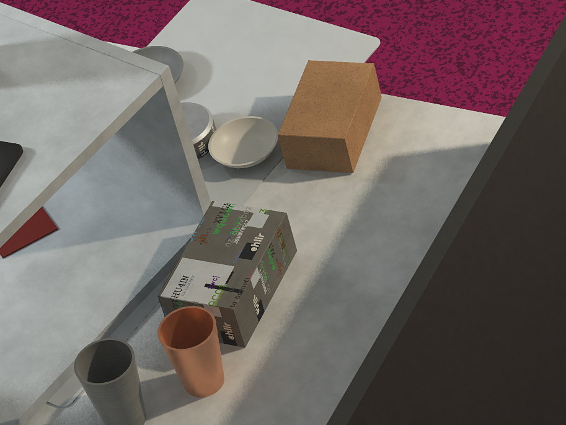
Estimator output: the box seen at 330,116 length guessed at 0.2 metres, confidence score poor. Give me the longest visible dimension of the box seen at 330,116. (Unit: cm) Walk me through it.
Distance ≈ 307.6 cm
Edges: (309, 169), (350, 62)
Size in pixels = sqrt((350 - 309)^2 + (169 - 62)^2) = 115 px
Focal length ≈ 2480 px
True size = distance * size in pixels / focal length = 307.6 * 115 / 2480 = 14.3 cm
